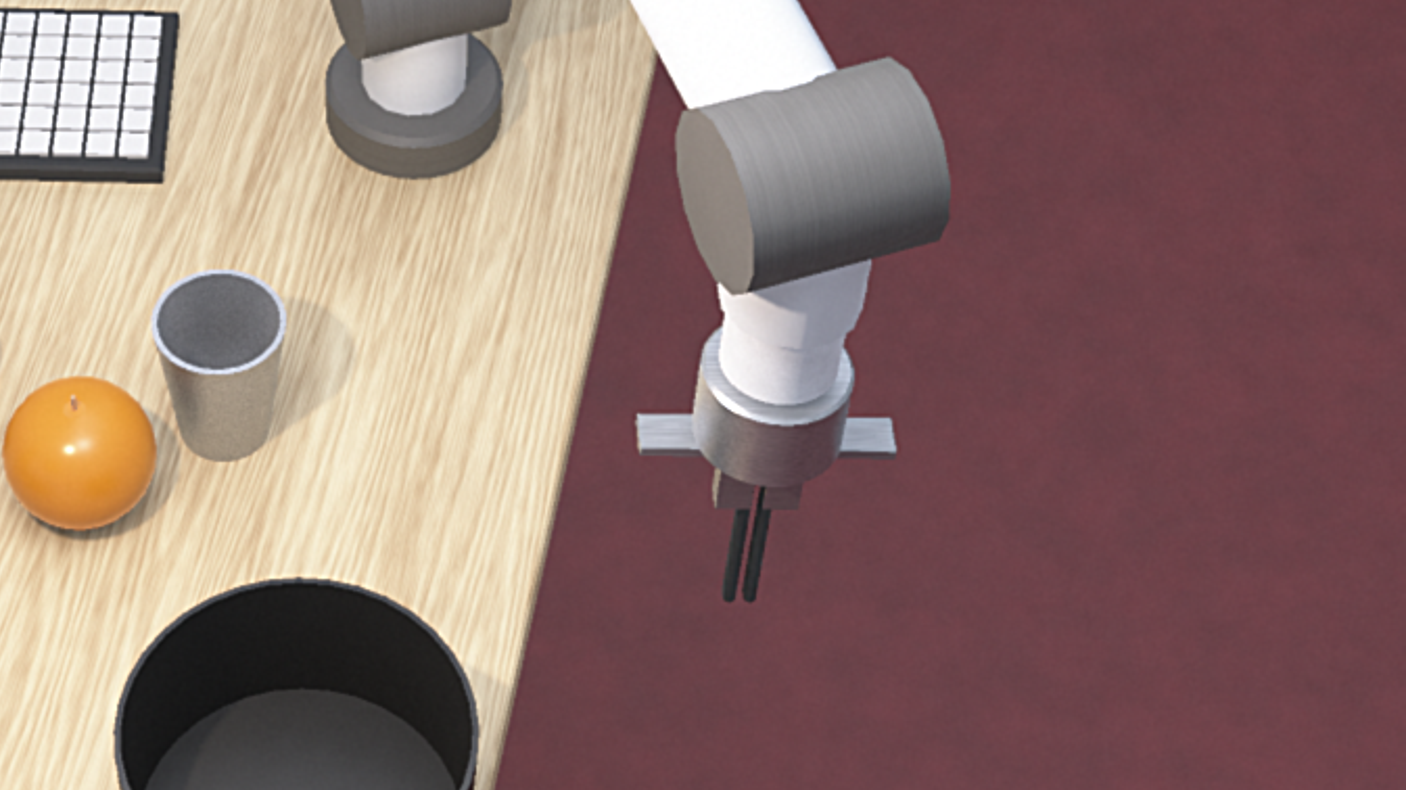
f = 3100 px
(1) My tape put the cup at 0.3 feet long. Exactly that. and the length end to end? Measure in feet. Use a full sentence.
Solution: The longest visible dimension of the cup is 0.3 feet.
